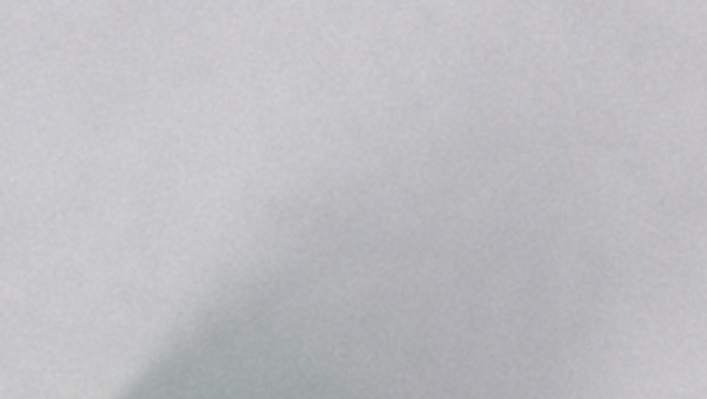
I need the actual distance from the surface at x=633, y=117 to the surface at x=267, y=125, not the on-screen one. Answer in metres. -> 0.08
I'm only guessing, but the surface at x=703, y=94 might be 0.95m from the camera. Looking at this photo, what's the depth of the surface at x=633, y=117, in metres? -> 0.29
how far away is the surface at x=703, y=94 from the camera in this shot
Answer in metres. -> 0.29
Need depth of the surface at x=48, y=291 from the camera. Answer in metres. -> 0.28
